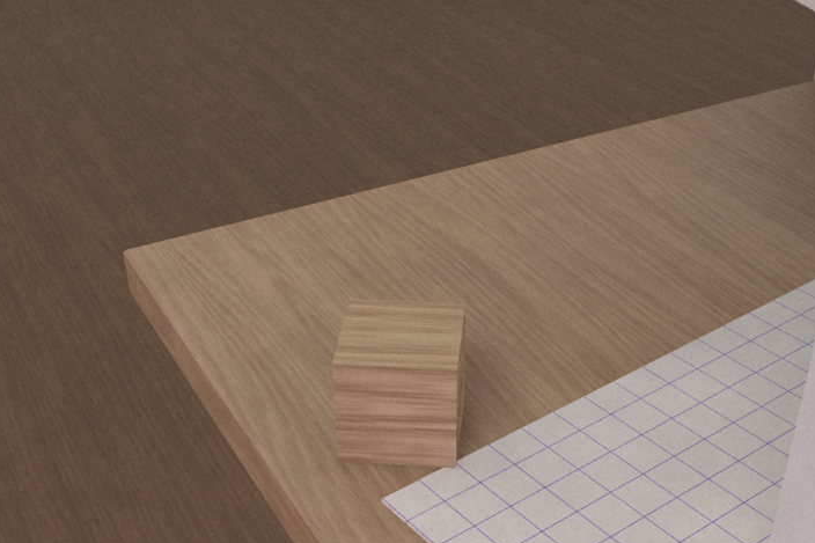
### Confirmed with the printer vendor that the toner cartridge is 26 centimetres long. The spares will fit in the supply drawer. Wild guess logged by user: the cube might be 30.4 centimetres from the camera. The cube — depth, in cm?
about 45.9 centimetres

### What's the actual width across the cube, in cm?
about 5.1 centimetres

